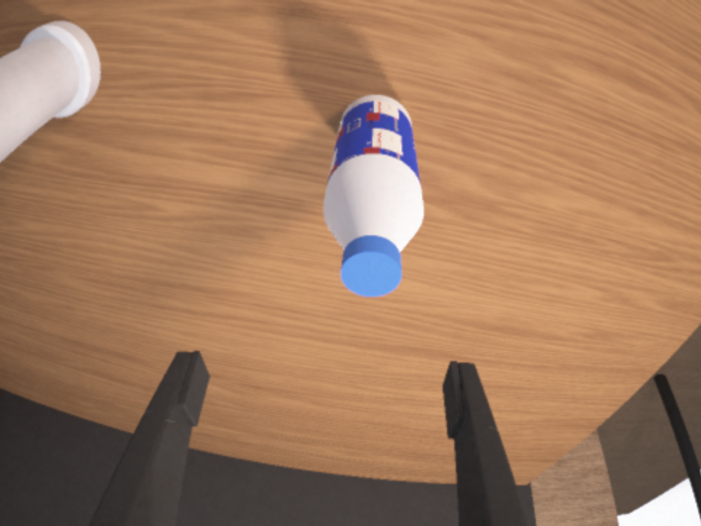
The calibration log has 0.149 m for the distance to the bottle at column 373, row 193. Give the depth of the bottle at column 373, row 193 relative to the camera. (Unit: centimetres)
14.9
